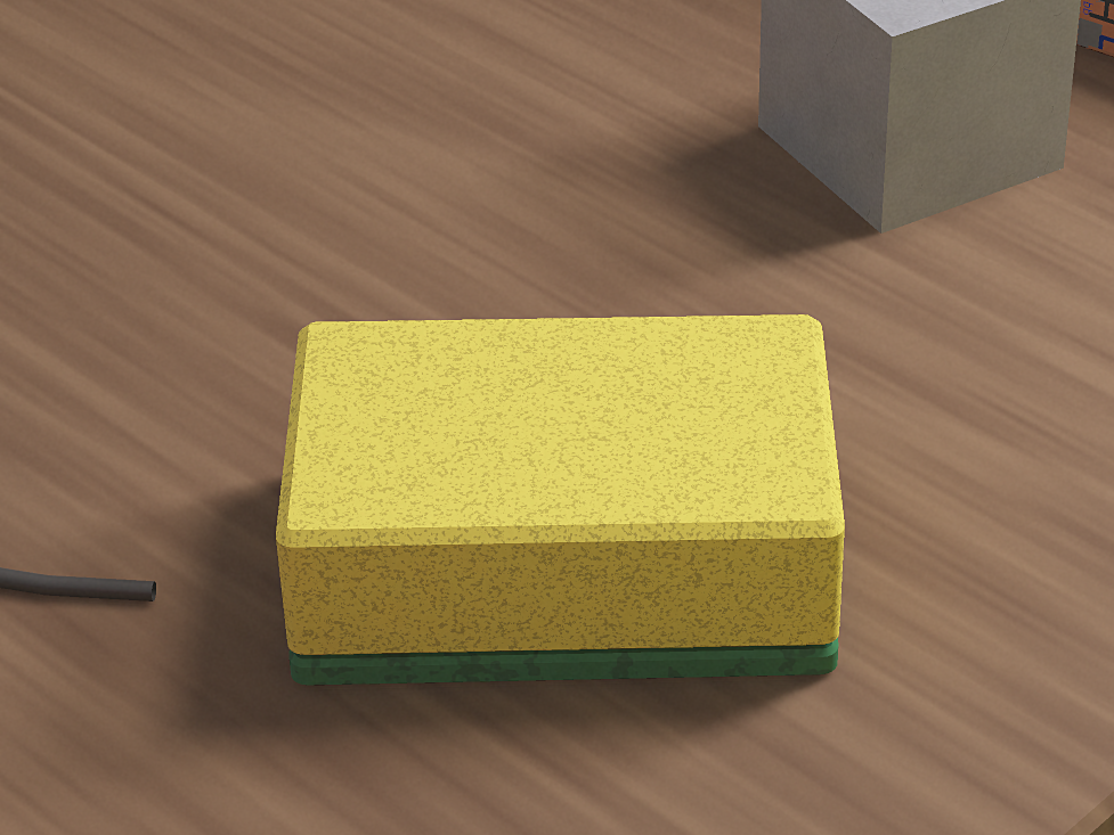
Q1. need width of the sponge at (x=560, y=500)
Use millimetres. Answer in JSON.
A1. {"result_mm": 92}

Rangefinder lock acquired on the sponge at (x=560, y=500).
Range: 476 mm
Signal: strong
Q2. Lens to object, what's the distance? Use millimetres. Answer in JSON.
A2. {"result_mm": 476}

